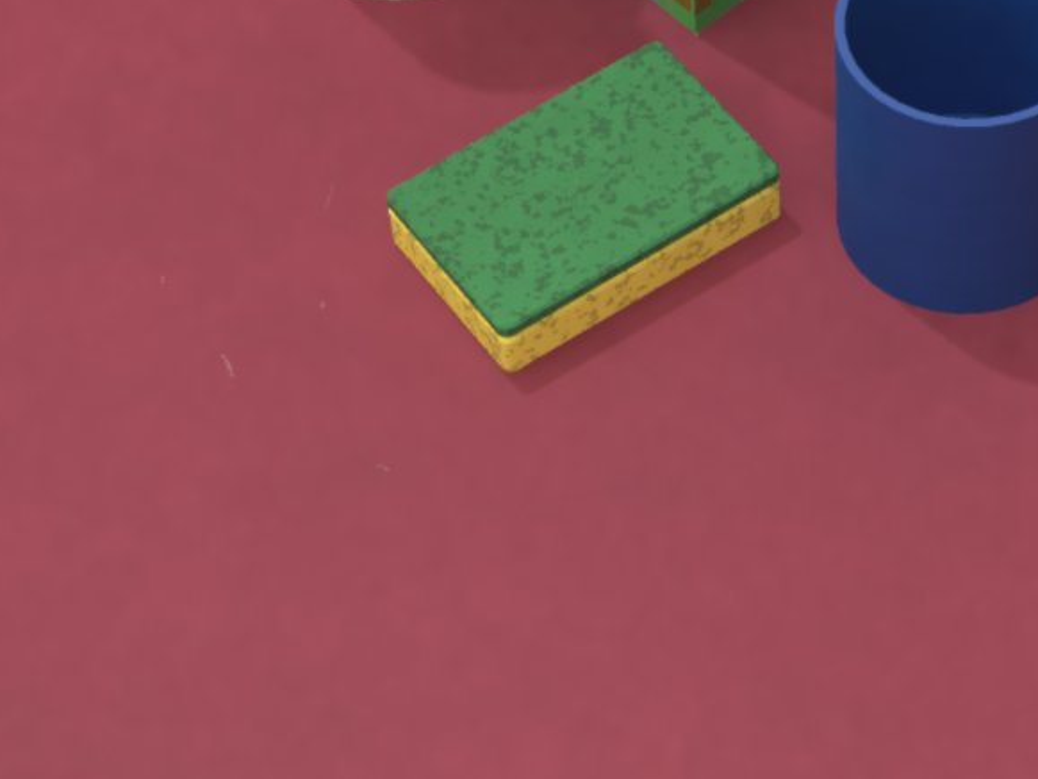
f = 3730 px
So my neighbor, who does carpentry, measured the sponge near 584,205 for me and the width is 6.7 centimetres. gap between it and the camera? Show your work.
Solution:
Physical span ≈ 6.7 cm (from the question)
Edges: (532, 111), (641, 297)
Apparent span = √((641 − 532)² + (297 − 111)²) = 216 px
Distance from the camera = focal length × physical span / apparent span = 3730 × 6.7 / 216 = 115.7 cm
